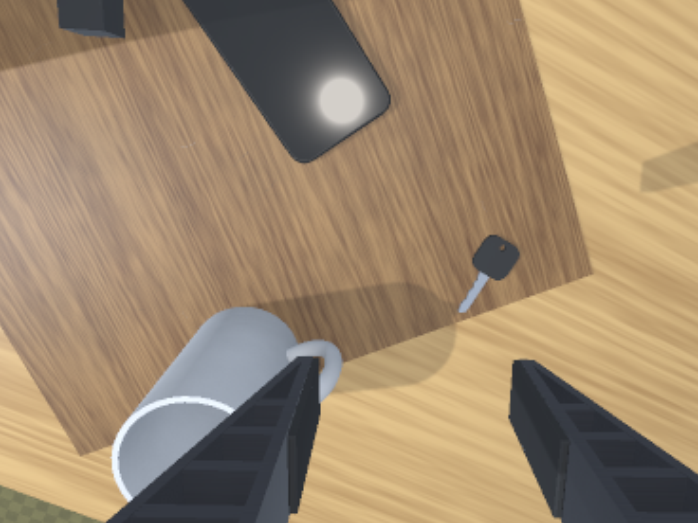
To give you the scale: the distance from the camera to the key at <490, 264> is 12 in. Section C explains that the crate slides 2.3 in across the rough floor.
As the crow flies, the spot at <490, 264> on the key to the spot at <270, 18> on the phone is 8 in.
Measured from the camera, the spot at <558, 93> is 10.8 in away.
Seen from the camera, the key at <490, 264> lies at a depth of 12 in.
